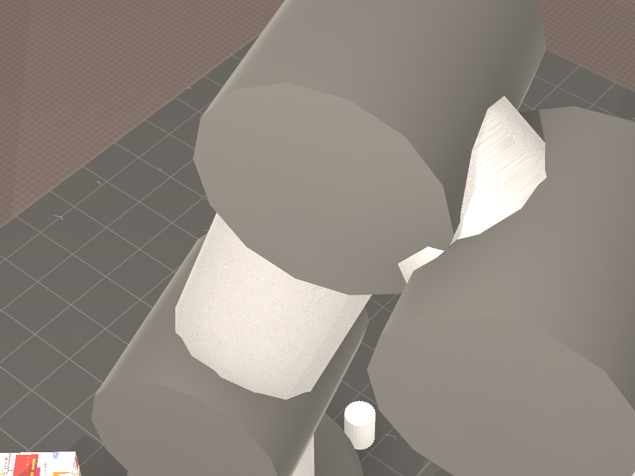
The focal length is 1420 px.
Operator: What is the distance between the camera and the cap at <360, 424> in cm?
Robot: The cap at <360, 424> sits about 83 centimeters away.
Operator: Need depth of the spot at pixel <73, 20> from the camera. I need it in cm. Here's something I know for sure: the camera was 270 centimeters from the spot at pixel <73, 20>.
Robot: 270 centimeters.
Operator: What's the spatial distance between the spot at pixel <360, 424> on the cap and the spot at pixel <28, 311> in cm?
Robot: I get 26 centimeters.
